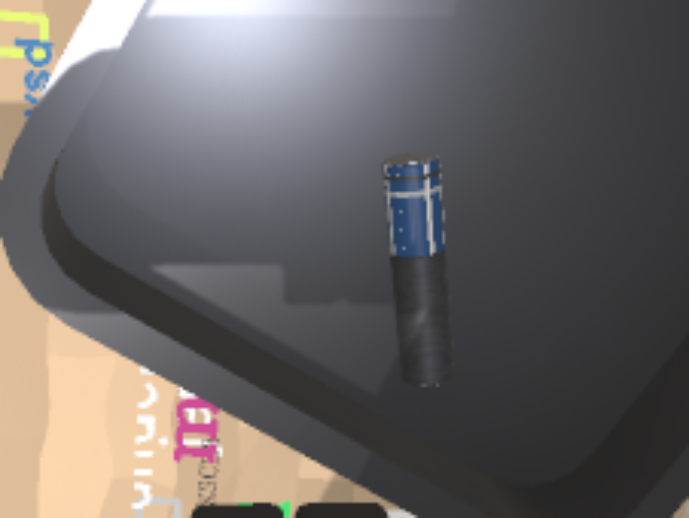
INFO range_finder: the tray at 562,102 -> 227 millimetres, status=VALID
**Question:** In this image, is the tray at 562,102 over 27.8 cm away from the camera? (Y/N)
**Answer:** N

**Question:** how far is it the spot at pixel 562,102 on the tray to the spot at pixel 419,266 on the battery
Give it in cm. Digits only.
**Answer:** 4.2

